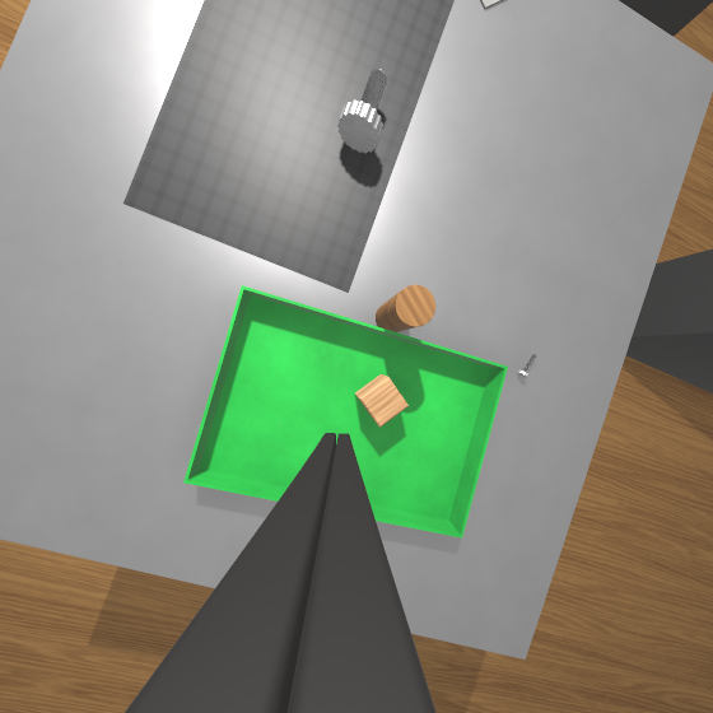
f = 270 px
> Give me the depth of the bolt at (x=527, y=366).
Approximately 349 millimetres.
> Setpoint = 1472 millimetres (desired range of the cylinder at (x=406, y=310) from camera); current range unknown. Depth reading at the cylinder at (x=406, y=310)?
Approximately 243 millimetres.
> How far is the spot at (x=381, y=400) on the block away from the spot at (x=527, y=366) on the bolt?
Approximately 206 millimetres.
